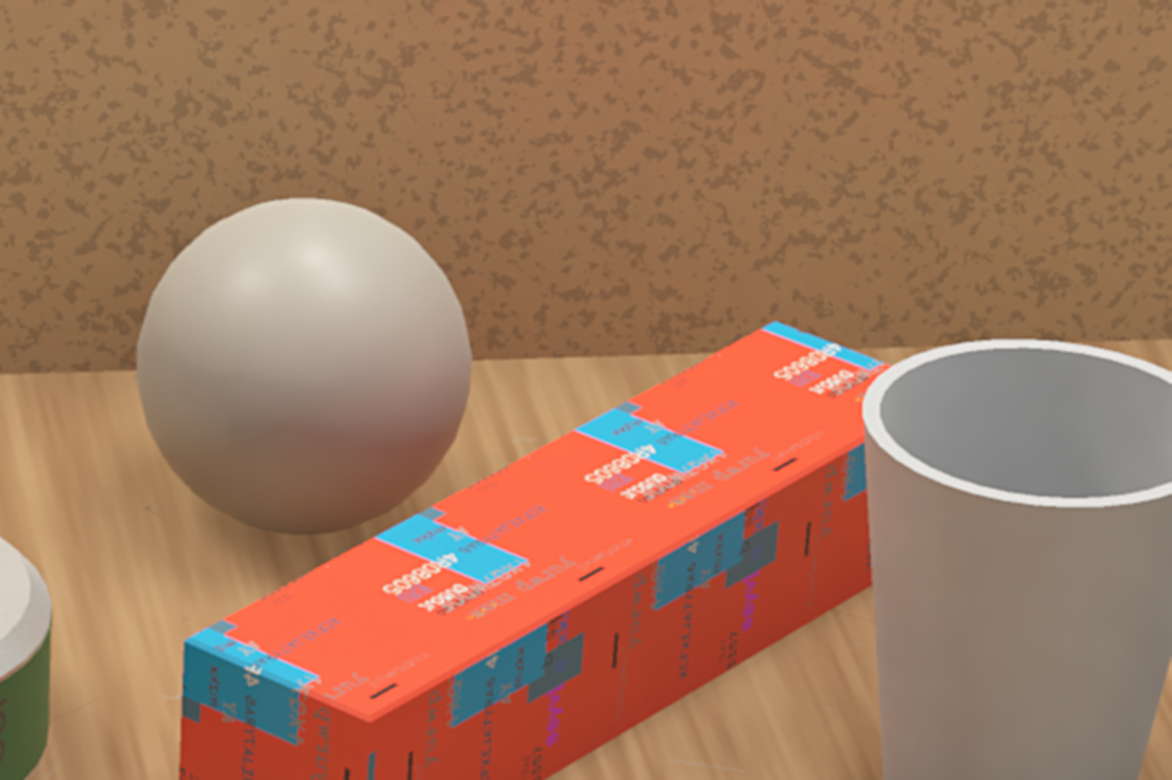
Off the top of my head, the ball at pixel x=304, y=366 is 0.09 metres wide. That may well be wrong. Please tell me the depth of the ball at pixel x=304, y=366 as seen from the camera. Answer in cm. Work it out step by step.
Real size ≈ 6.6 cm
Endpoints: (186, 249), (422, 484)
Size in pixels = √((422 − 186)² + (484 − 249)²) = 333 px
Focal length ≈ 6730 px
Depth = focal length × real size / size in pixels = 6730 × 6.6 / 333 = 133.4 cm
